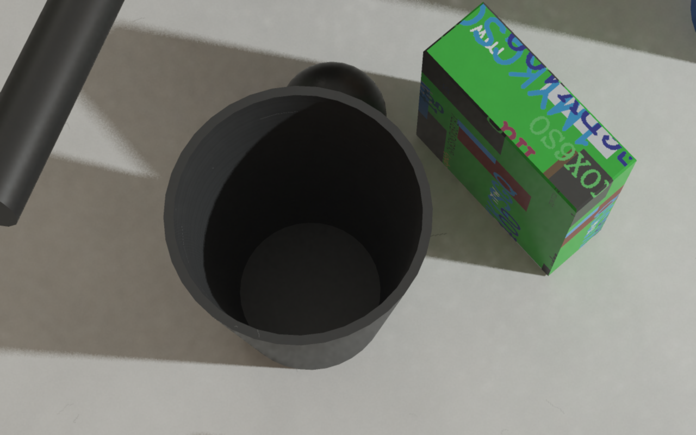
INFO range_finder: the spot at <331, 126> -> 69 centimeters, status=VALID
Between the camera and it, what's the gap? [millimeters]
690

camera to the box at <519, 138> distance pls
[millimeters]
690

